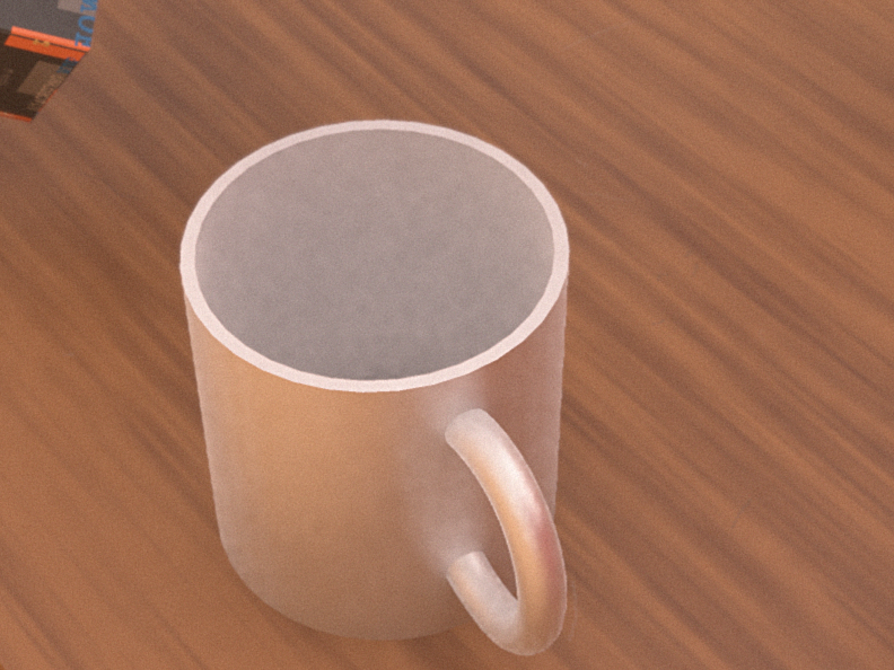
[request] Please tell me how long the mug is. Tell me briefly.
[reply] About 0.116 metres, I think.
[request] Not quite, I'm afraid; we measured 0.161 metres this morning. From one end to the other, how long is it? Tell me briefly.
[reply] 0.161 metres.
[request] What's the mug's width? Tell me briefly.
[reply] 0.108 metres
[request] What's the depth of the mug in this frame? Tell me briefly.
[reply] 0.575 metres.
